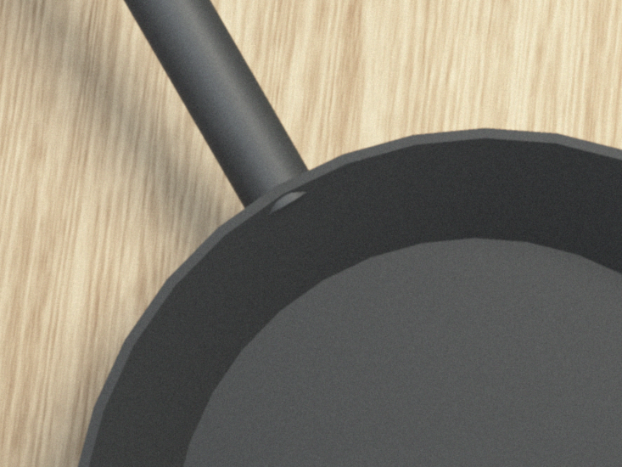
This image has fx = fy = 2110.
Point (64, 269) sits 65 cm from the camera.
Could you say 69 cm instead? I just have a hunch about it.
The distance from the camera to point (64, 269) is 65 cm.
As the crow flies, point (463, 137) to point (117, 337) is 12 cm.
